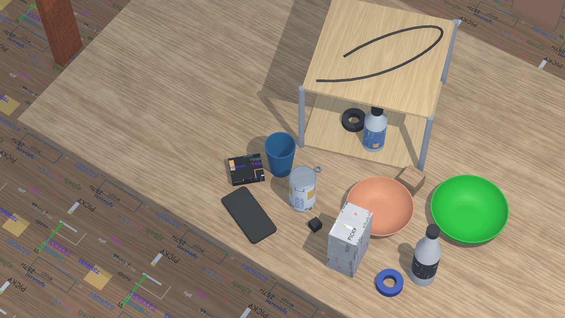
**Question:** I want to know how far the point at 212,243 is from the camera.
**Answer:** The camera sees the point at 212,243 at a depth of 3.37 m.

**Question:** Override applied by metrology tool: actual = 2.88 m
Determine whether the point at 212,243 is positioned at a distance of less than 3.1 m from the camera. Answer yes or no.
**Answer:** Yes.

